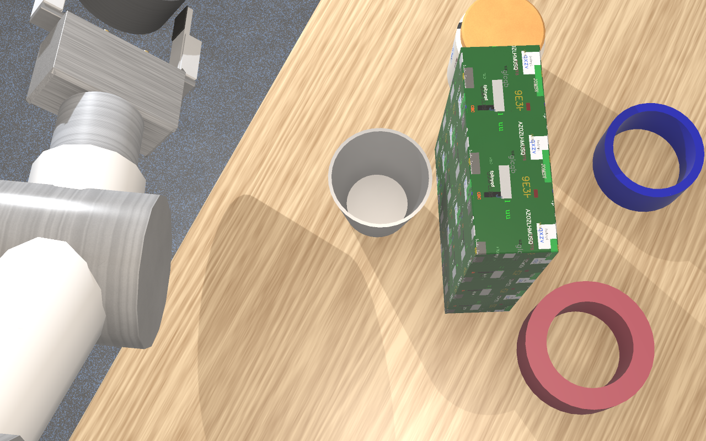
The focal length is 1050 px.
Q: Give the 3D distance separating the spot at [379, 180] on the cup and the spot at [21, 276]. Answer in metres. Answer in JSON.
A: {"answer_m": 0.45}
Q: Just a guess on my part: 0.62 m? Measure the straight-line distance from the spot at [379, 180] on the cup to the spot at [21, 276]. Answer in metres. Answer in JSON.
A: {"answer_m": 0.45}
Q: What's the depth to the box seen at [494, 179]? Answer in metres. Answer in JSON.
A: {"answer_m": 0.76}
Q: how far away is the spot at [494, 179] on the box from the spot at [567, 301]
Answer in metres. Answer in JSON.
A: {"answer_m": 0.21}
